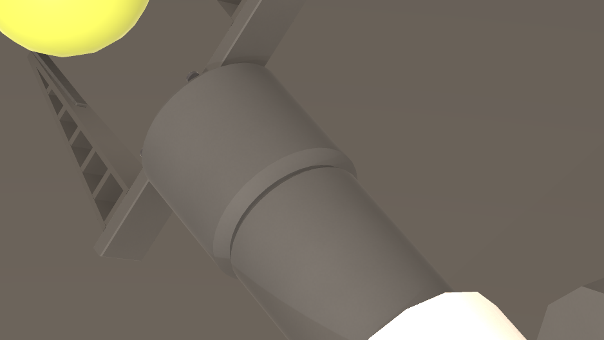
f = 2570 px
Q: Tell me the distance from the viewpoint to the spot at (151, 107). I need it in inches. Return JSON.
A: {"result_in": 103.3}
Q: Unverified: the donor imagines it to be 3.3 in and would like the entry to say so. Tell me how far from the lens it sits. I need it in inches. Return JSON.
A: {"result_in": 103.3}
